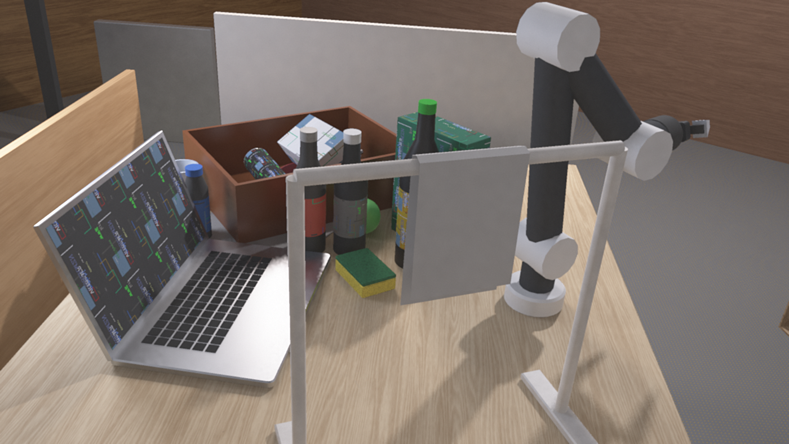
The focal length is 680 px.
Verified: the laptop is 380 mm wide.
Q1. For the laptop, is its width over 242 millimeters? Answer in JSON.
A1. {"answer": true}

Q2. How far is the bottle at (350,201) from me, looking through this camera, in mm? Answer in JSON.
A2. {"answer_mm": 1170}

